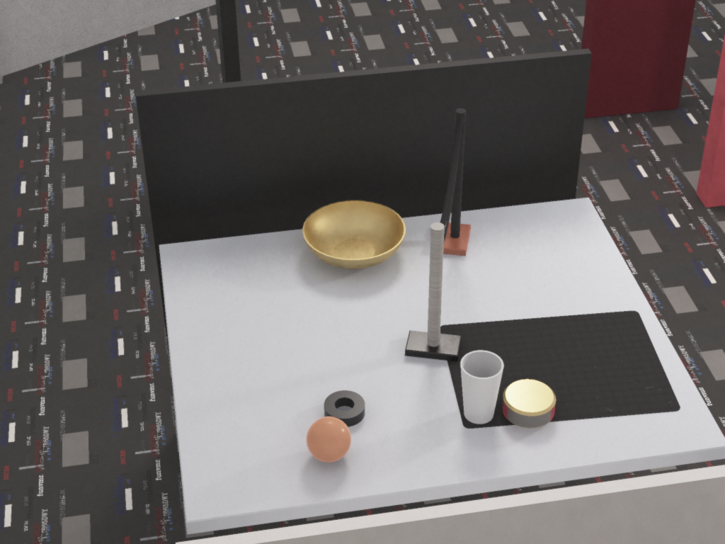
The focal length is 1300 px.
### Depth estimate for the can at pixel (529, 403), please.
2.08 m

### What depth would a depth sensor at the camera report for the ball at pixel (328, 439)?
1.98 m

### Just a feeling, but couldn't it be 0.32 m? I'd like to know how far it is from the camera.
1.98 m

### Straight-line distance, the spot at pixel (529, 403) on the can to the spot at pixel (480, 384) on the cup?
0.1 m

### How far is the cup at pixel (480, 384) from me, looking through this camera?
2.03 m

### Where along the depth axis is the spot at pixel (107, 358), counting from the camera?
3.14 m

